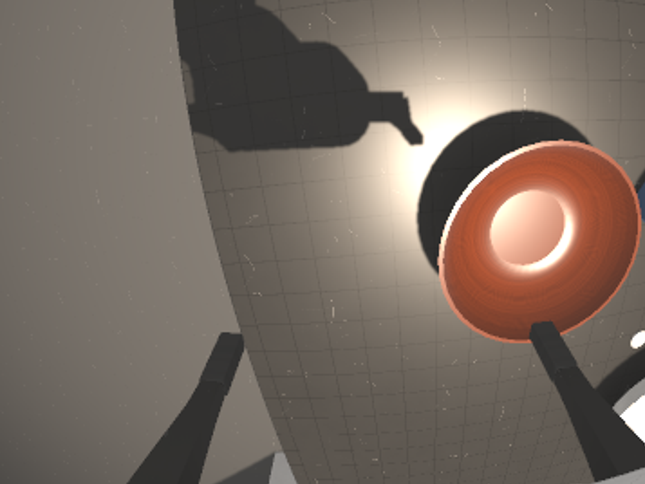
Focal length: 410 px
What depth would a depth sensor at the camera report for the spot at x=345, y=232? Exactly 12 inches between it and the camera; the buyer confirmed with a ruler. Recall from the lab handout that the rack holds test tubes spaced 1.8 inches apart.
12 inches
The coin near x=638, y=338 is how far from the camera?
around 13 inches
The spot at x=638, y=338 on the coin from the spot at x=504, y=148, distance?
around 10 inches
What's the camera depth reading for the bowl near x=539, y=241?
around 11 inches
